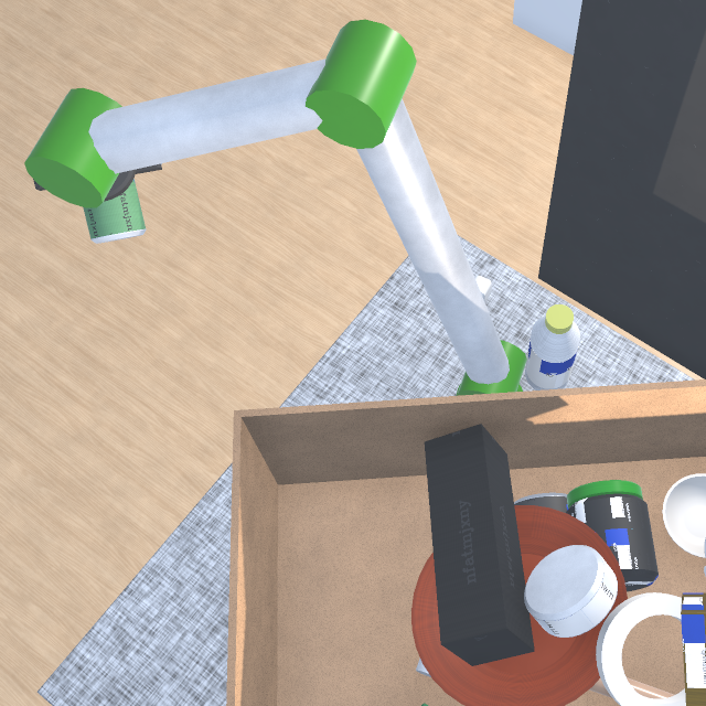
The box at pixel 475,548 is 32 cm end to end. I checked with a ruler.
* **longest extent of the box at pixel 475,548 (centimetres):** 32
